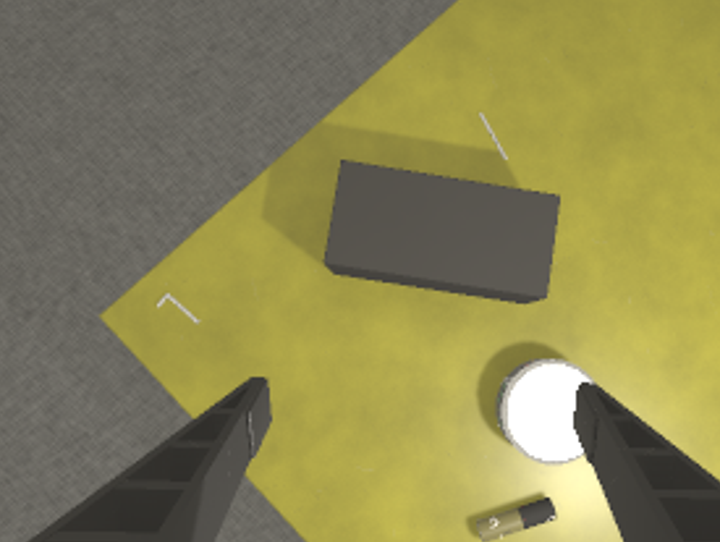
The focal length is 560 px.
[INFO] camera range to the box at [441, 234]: 42 cm
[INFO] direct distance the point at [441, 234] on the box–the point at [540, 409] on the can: 16.3 cm
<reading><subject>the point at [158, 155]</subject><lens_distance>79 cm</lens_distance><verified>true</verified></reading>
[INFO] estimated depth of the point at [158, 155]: 79 cm
